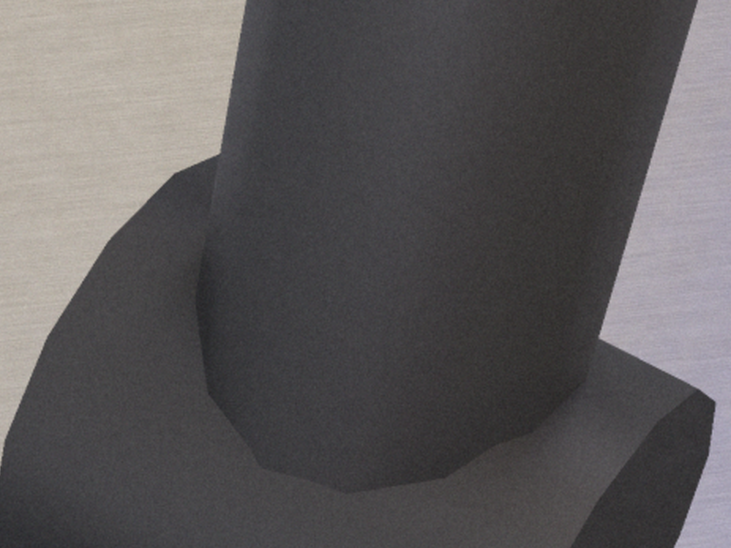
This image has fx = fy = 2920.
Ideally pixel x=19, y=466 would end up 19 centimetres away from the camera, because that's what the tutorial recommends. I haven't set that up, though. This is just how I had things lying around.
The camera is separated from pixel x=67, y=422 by 52.3 centimetres.
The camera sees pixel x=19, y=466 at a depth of 52.9 centimetres.
